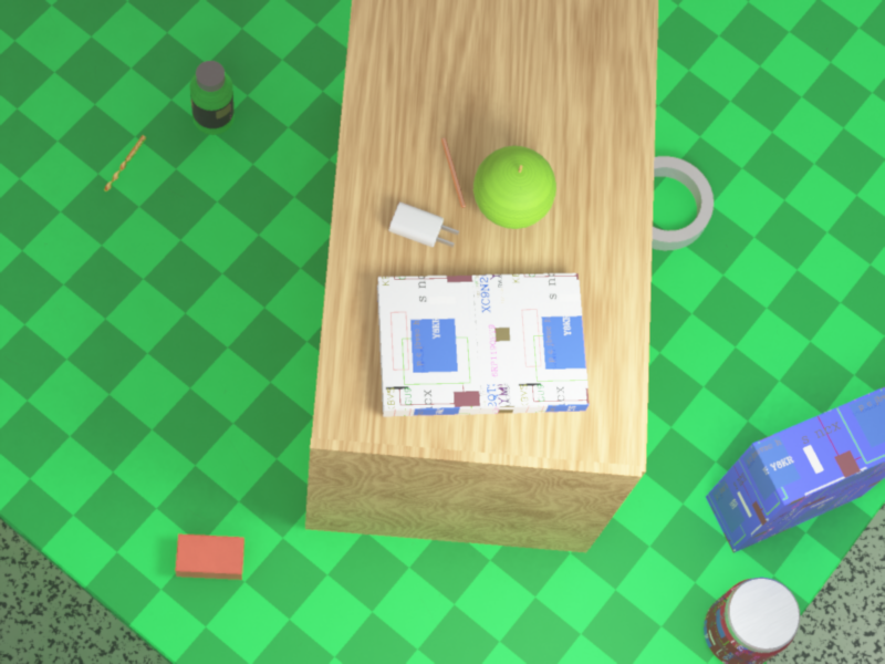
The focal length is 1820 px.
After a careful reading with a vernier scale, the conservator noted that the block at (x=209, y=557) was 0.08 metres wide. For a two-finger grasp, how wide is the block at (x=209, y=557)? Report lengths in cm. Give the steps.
Real span = 8.0 cm (from the question)
Answer: 8.0 cm
